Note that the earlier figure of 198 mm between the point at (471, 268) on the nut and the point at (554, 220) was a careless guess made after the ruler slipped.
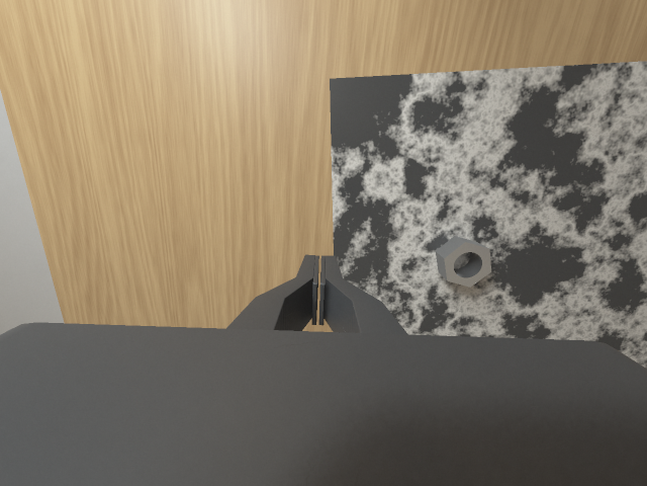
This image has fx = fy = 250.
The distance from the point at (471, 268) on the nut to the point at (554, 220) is 84 mm.
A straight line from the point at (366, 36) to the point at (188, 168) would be 185 mm long.
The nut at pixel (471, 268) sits 229 mm from the camera.
